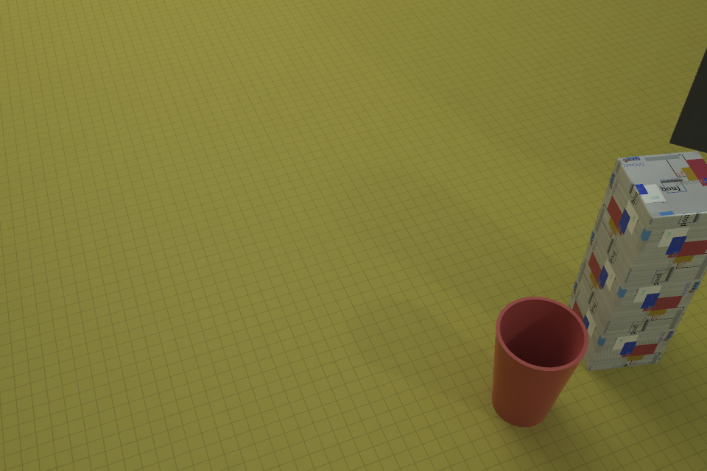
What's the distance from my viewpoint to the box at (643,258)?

54.8 centimetres.

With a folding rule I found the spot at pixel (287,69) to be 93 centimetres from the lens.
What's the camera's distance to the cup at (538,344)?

58.2 centimetres.

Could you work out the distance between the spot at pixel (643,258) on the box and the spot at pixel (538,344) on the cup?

11.1 centimetres.

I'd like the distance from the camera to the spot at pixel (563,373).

51.7 centimetres.

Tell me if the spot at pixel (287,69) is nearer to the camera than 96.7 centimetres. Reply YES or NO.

YES.

